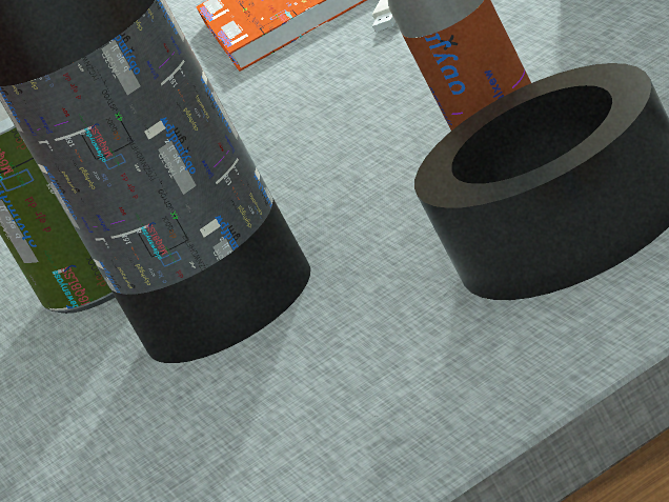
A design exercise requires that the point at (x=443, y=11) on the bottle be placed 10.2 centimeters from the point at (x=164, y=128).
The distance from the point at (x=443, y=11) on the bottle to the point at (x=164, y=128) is 13.7 centimeters.
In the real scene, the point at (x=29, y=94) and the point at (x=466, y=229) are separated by 20.8 centimeters, point to point.
